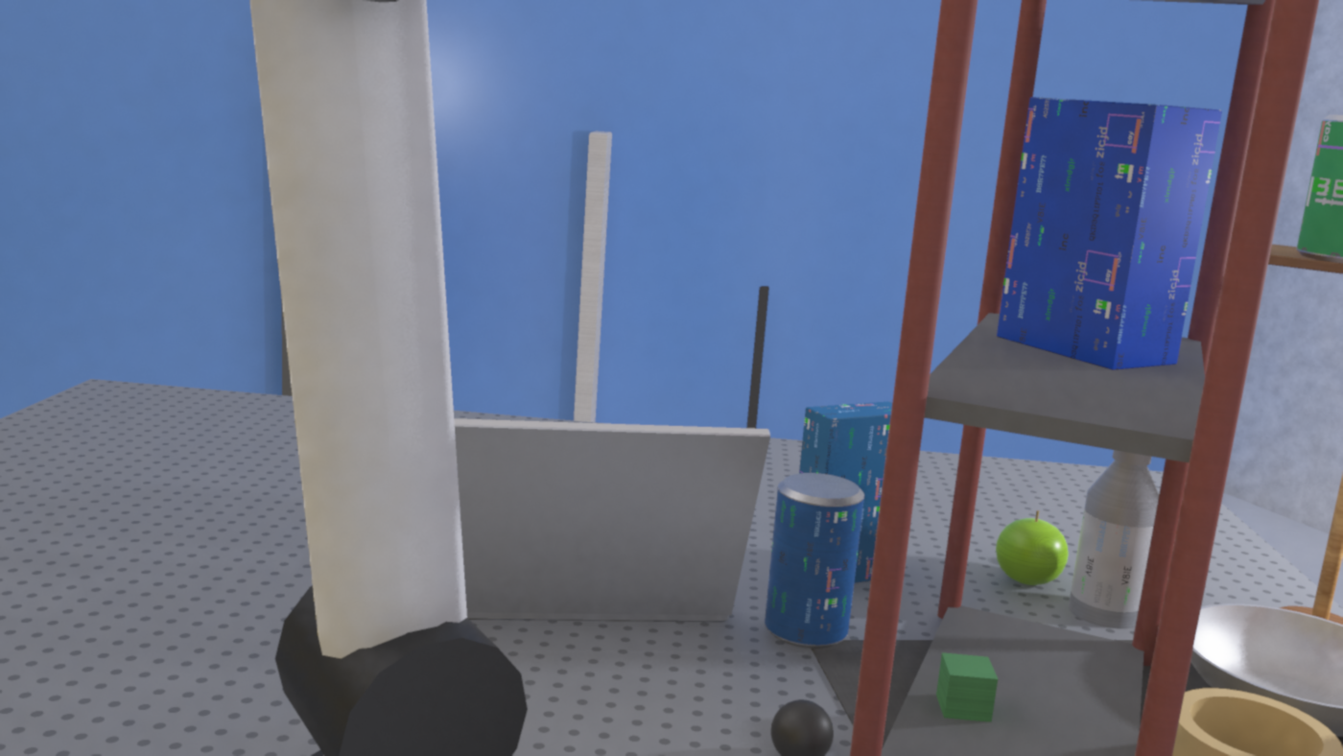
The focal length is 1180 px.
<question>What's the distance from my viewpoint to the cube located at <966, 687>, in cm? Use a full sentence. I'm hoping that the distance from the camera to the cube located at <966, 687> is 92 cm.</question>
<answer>Relative to the camera, the cube located at <966, 687> sits at a depth of 78.8 cm.</answer>
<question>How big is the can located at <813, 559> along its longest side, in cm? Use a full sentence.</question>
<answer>Along its longest axis, the can located at <813, 559> measures 13.3 cm.</answer>
